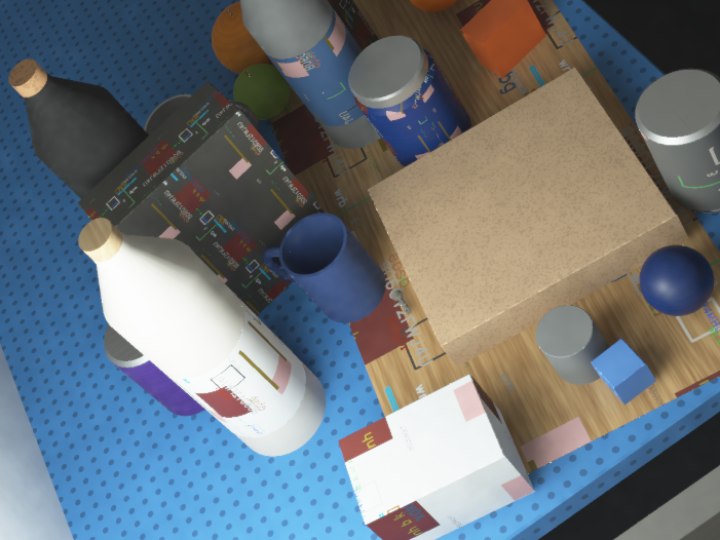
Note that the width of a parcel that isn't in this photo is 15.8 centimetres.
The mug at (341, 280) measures 6.5 centimetres across.
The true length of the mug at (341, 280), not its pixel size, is 10.6 centimetres.
